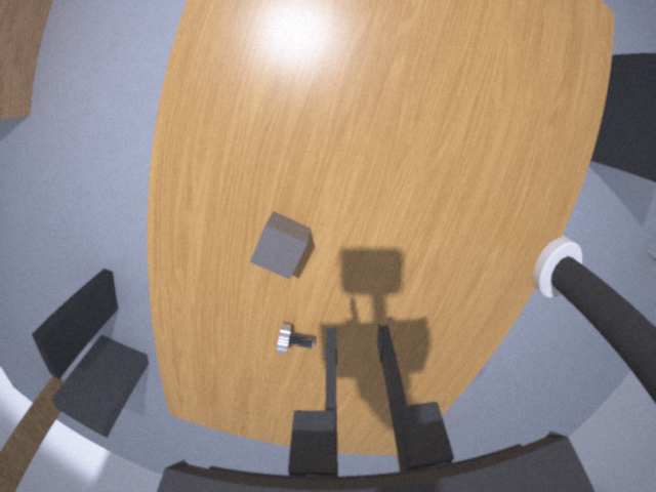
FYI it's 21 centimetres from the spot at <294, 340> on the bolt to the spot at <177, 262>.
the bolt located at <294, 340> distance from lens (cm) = 40
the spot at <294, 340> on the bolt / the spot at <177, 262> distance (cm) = 21
